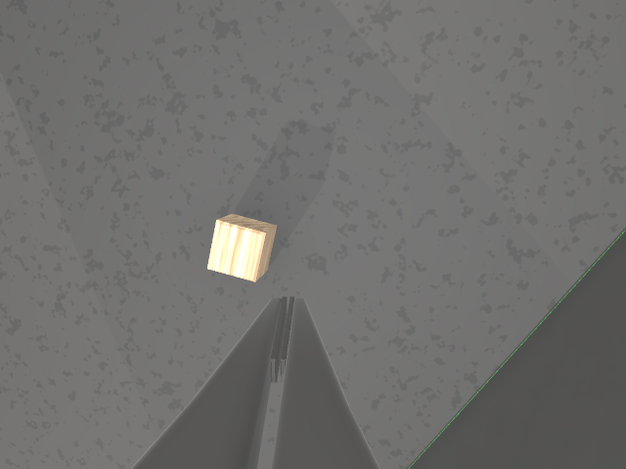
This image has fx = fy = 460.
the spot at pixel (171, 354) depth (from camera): 30 centimeters.
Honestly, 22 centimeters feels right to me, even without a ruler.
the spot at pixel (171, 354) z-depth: 30 centimeters.
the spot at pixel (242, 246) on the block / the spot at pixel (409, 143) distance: 11 centimeters.
